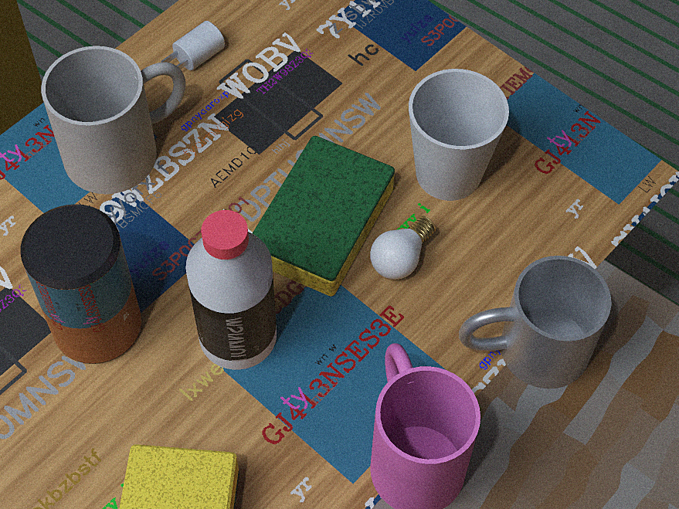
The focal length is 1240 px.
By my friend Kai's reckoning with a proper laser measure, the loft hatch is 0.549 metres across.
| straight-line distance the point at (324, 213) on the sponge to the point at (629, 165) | 0.261 metres |
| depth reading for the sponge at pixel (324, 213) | 0.948 metres |
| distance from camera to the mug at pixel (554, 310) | 0.938 metres |
